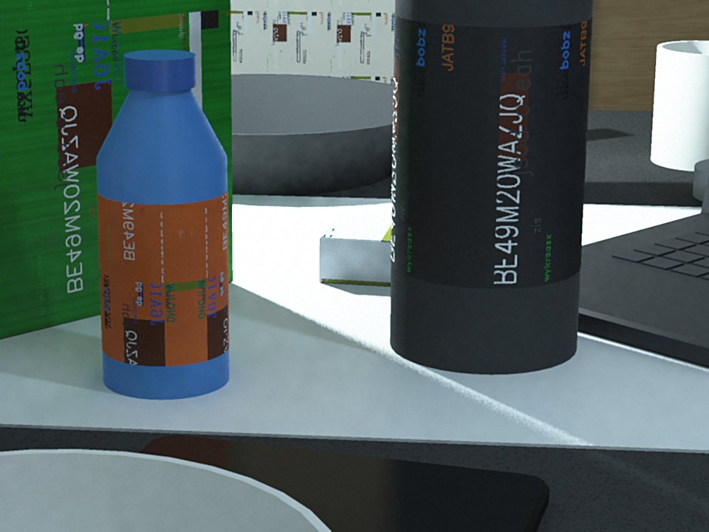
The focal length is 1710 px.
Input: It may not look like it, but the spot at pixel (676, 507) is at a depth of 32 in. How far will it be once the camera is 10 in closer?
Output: 22 in
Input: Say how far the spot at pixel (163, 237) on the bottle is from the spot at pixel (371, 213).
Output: 13 in
